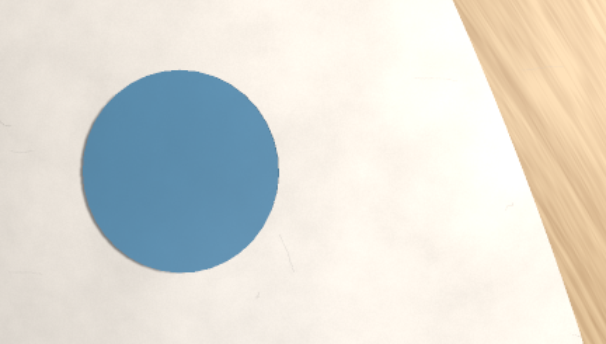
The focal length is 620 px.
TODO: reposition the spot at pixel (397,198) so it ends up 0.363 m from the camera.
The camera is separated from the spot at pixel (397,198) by 0.276 m.
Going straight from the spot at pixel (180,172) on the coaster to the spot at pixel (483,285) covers 0.15 m.
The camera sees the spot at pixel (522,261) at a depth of 0.277 m.
